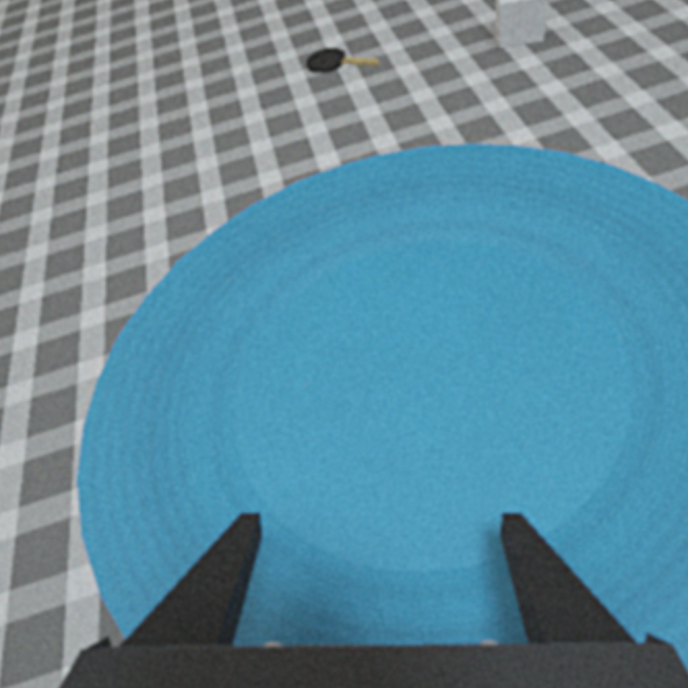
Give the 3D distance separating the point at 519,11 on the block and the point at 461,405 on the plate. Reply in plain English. They're about 241 millimeters apart.
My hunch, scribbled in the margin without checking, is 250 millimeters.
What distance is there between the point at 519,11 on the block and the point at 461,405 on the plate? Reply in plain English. My estimate is 241 millimeters.
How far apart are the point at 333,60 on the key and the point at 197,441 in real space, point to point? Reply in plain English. ~257 millimeters
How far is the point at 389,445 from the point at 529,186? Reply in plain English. Estimated: 126 millimeters.
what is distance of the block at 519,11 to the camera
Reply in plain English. 318 millimeters.
